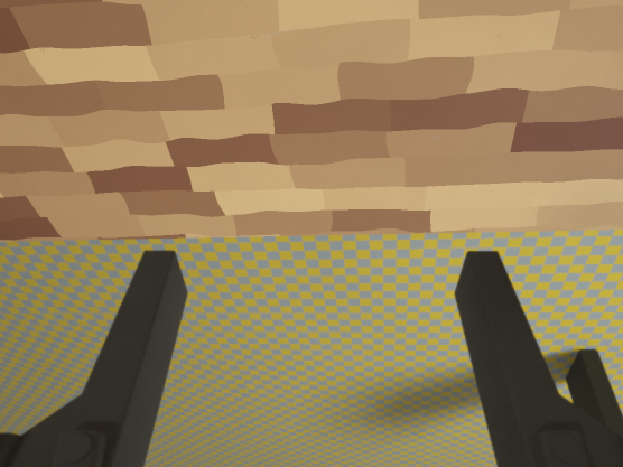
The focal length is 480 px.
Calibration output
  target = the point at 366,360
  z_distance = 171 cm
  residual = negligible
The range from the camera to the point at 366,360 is 171 cm.
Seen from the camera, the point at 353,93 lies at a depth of 21.5 cm.
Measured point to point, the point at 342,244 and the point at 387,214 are 104.5 cm apart.
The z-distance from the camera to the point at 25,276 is 152.1 cm.
